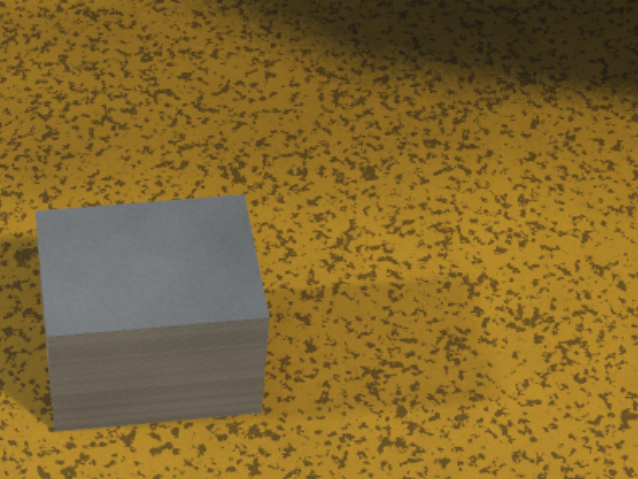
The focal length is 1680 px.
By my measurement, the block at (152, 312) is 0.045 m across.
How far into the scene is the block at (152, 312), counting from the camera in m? 0.338
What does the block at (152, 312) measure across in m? 0.045
